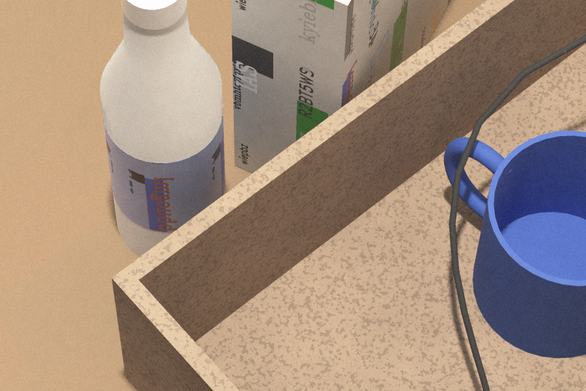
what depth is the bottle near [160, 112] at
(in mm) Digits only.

1038

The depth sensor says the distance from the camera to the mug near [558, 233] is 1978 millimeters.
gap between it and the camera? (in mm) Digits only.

1978

